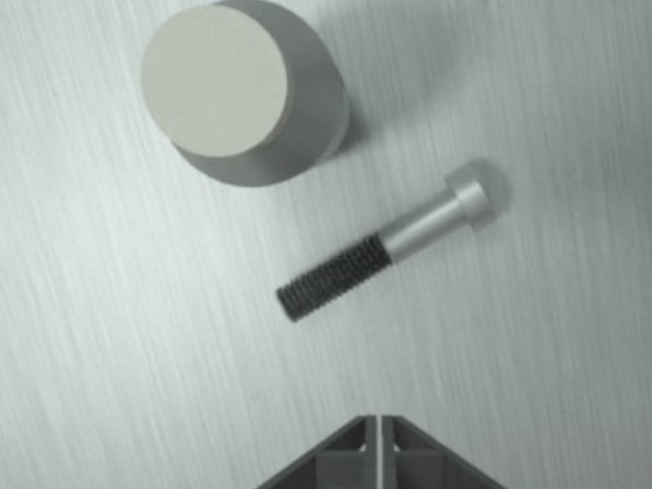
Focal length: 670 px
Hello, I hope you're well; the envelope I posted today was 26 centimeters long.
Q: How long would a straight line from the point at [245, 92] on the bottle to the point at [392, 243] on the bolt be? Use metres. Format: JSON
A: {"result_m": 0.12}
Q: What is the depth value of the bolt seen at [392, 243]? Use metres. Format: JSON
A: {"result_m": 0.25}
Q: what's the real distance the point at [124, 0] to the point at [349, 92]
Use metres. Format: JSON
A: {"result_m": 0.09}
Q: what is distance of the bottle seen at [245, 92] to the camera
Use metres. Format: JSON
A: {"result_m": 0.141}
